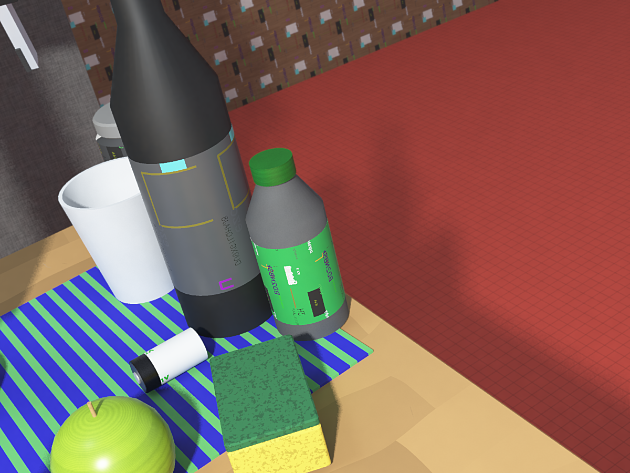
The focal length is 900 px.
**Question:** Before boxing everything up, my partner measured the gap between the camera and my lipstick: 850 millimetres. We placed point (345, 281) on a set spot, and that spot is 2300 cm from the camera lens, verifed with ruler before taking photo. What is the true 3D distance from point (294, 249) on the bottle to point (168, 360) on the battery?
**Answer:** 120 millimetres

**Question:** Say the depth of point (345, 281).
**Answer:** That 2300 cm doesn't fit this picture. I'd estimate 2326 millimetres.

